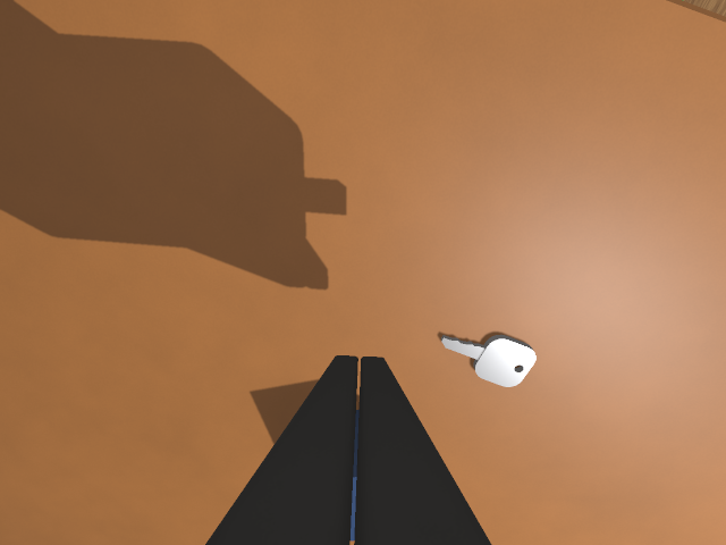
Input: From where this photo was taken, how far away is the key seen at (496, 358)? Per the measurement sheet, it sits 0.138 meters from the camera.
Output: 0.138 meters
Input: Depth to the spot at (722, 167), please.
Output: 0.111 meters
